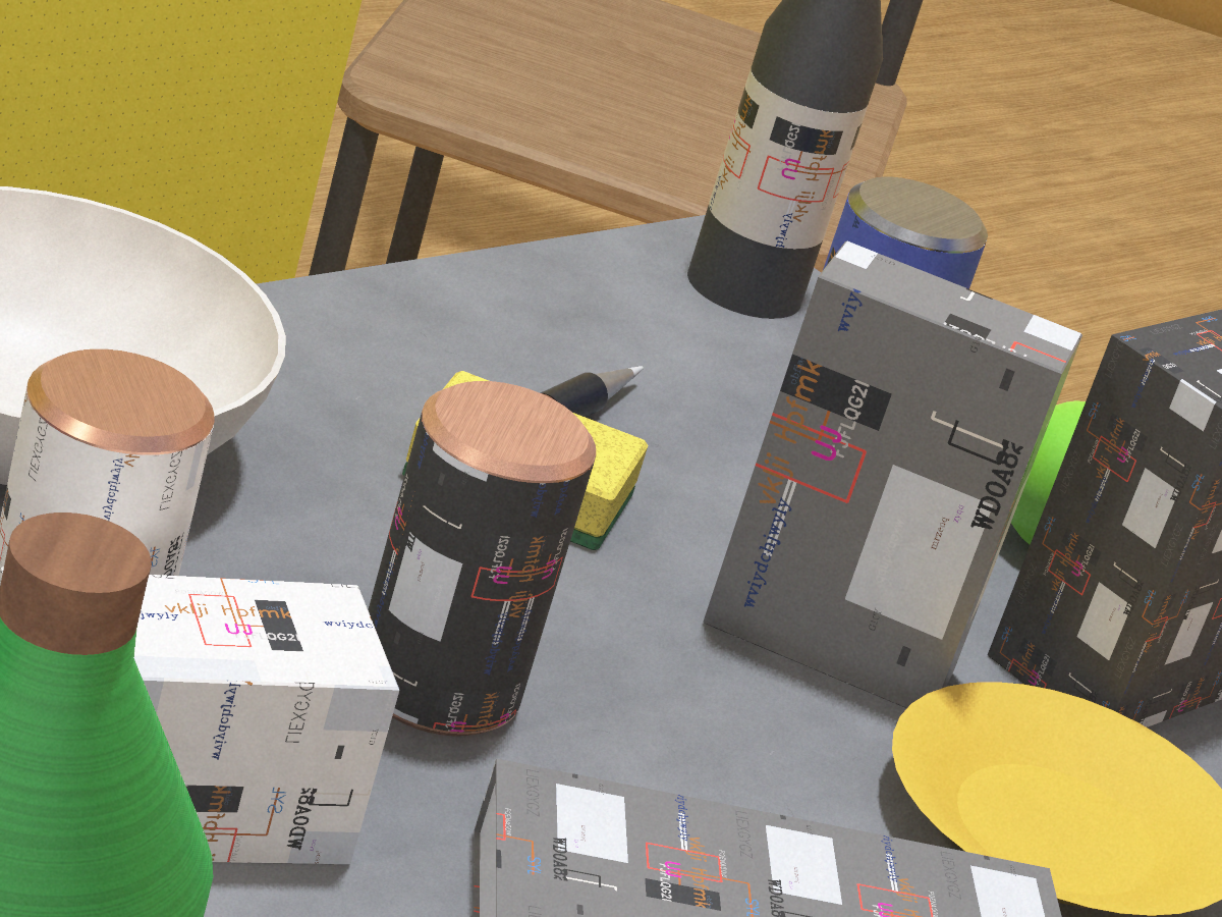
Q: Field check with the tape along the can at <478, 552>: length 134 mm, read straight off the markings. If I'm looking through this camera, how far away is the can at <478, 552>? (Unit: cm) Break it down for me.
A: True size ≈ 13.4 cm (given)
Opposite edges: (424, 731), (521, 388)
Size in pixels = √((521 - 424)² + (731 - 388)²) = 356 px
Focal length ≈ 3160 px
Depth = focal length · true size / size in pixels = 3160 · 13.4 / 356 = 118.9 cm
